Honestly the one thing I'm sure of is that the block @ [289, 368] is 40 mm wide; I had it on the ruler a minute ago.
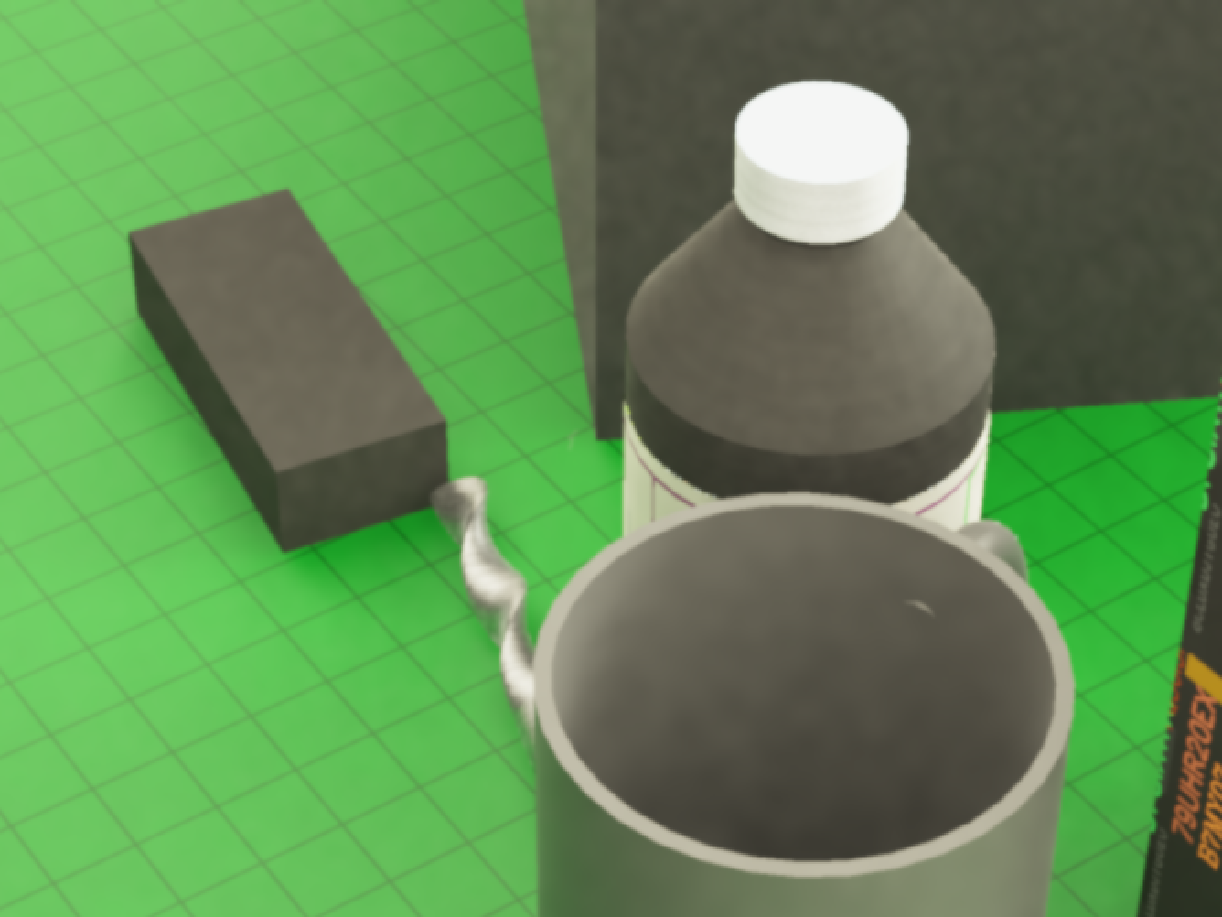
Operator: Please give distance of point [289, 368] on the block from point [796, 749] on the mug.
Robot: 158 mm
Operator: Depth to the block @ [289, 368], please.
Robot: 679 mm
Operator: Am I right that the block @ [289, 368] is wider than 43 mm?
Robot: no
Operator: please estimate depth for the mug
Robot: 575 mm
